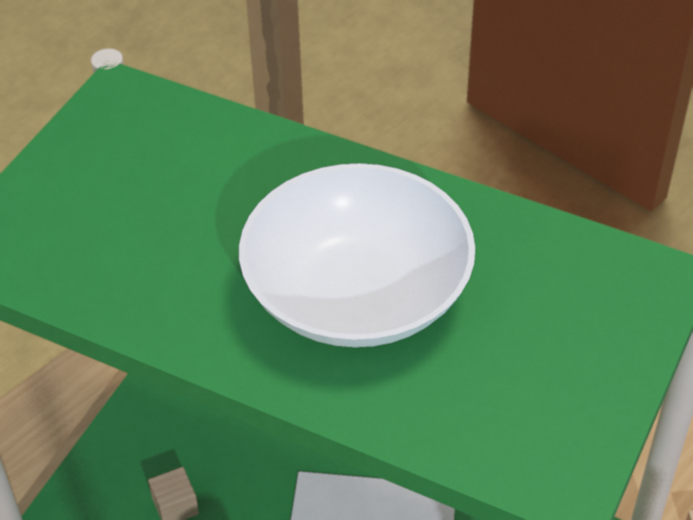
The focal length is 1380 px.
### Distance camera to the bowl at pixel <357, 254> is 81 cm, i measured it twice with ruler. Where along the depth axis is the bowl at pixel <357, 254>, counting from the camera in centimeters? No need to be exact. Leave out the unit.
81

